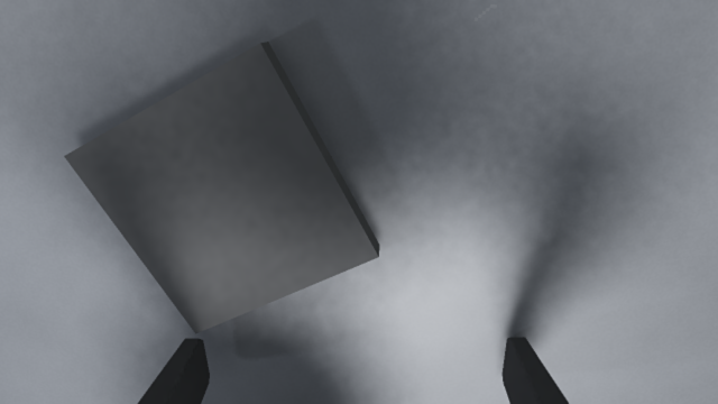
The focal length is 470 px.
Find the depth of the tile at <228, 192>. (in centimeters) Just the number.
12
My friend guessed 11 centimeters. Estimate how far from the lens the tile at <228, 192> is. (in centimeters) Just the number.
12
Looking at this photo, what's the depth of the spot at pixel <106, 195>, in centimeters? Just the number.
12.3
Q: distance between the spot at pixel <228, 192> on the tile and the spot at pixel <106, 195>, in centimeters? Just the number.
3.3
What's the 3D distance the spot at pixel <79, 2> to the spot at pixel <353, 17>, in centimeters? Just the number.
6.7
